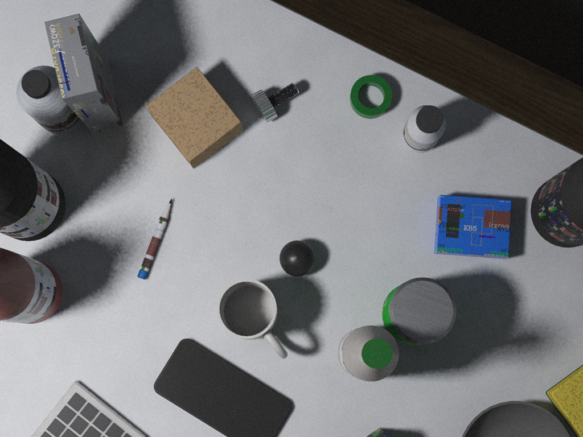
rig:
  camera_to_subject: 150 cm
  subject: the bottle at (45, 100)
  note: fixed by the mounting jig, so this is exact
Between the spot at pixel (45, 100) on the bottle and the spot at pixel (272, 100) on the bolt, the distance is 31 cm.
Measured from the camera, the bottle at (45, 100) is 150 cm away.
